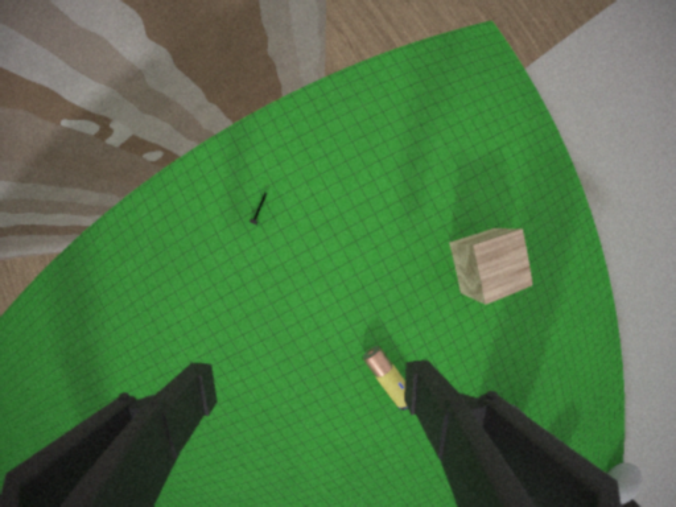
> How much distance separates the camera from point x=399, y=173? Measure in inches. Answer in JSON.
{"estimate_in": 7.9}
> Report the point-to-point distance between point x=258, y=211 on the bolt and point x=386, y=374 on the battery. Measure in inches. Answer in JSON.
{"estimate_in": 5.2}
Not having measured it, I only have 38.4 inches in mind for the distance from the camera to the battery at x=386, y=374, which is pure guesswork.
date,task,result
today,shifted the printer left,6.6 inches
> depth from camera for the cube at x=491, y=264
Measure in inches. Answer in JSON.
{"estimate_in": 6.7}
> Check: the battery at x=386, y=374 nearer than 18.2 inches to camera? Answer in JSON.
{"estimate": true}
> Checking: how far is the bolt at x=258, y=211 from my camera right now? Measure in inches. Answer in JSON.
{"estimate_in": 7.6}
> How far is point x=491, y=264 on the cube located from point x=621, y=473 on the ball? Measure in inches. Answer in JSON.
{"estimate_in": 14.5}
